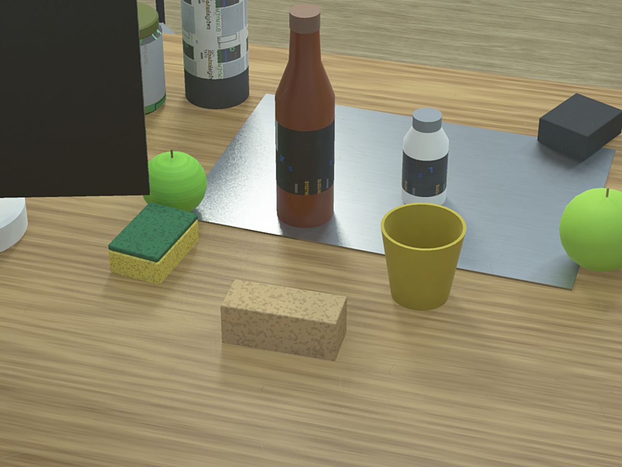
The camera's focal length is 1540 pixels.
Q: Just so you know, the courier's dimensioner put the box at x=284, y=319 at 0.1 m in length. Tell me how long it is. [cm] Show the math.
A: Physical size ≈ 10.0 cm (from the question)
No estimate is needed, so the answer is 10.0 cm.
